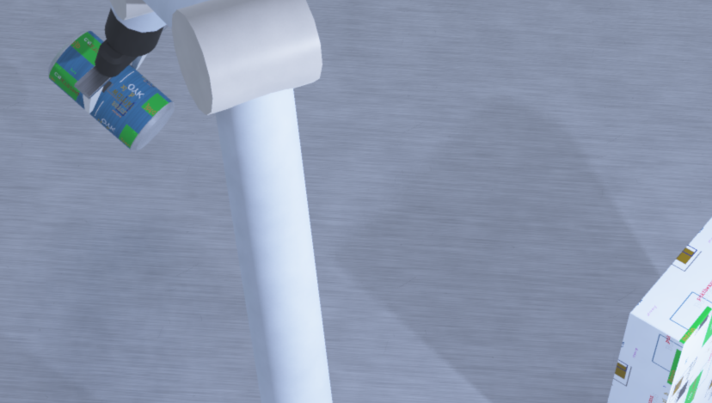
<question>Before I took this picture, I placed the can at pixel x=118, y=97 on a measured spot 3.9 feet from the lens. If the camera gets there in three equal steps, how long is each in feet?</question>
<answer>That comes to 1.3 feet.</answer>
